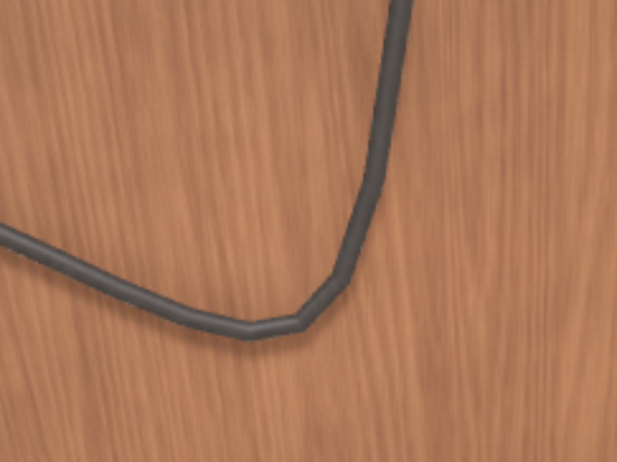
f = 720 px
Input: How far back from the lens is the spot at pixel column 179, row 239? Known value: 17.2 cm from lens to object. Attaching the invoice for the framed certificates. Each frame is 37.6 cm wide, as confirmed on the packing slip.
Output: 17.2 cm.
